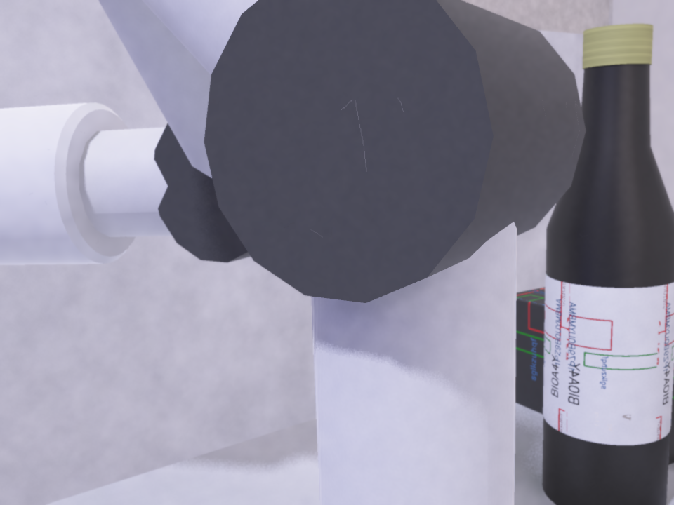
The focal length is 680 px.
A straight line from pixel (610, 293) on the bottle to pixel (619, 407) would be 54 mm long.
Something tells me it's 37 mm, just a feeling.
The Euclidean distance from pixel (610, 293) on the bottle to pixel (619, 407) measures 54 mm.
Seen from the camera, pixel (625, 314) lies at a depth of 307 mm.
